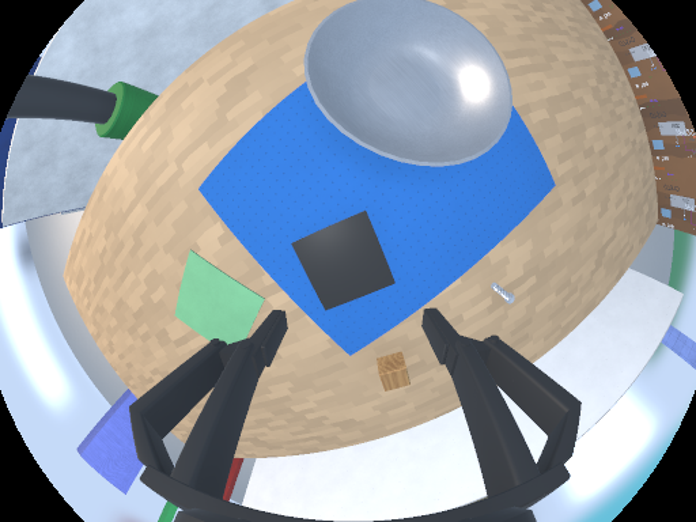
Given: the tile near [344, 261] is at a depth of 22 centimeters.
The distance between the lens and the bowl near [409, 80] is 17 centimeters.
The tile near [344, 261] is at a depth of 22 centimeters.
